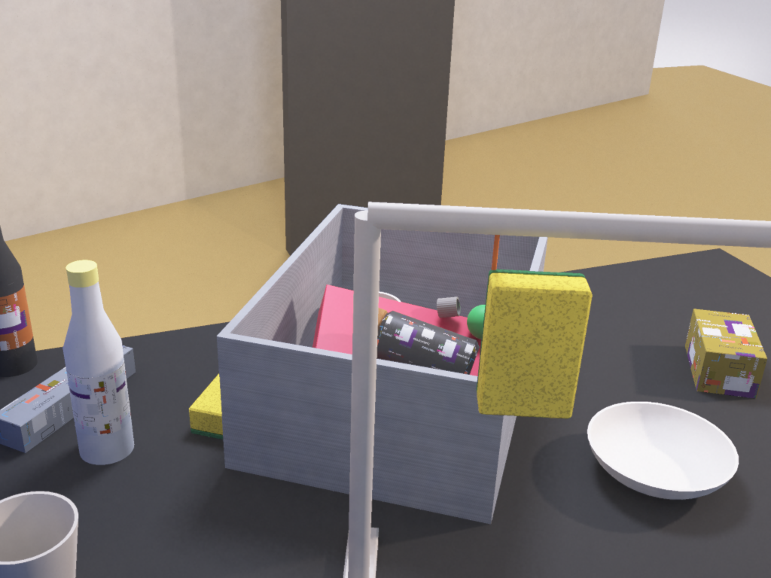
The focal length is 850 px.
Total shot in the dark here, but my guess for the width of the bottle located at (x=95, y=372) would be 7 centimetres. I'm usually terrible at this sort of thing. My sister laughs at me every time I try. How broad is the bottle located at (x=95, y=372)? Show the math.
Distance from the camera ~ 90.3 cm
Edges: (66, 365), (122, 358)
Span in the image = sqrt((122 - 66)**2 + (365 - 358)**2) = 56 px
Real span = distance from the camera * span in the image / focal length = 90.3 * 56 / 850 = 5.9 cm
